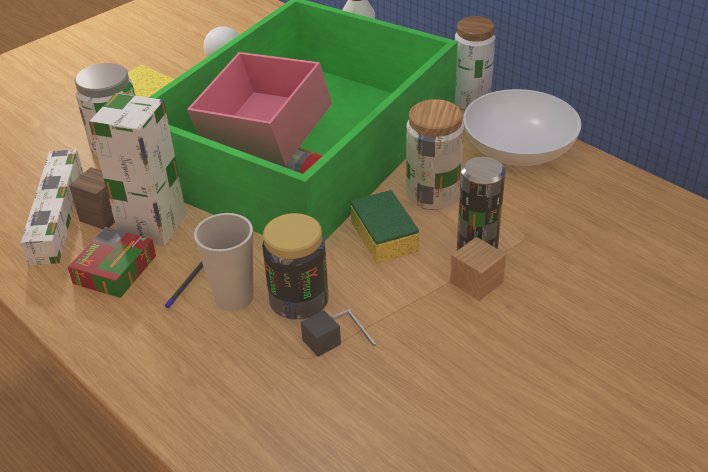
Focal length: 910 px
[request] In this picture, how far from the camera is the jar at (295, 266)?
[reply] Its depth is about 103.4 cm.
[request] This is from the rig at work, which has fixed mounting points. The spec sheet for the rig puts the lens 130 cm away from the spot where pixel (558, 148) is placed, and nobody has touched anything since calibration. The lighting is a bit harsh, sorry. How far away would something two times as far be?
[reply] That comes to 260 cm.
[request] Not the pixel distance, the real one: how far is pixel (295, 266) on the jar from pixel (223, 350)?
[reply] Straight line: 13.9 cm.
